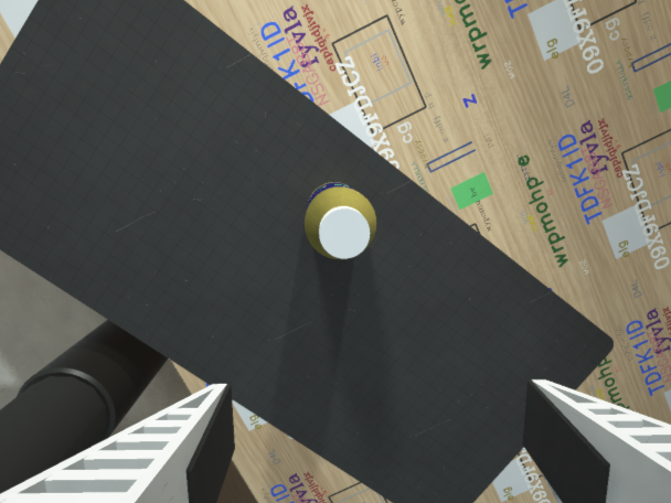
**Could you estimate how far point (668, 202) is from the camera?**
Looks like 16.1 inches.

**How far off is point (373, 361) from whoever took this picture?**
16.8 inches or so.

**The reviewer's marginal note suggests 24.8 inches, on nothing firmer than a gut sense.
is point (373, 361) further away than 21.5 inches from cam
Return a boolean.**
False

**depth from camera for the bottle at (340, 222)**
Looks like 10.2 inches.

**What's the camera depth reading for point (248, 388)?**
Somewhere near 16.8 inches.

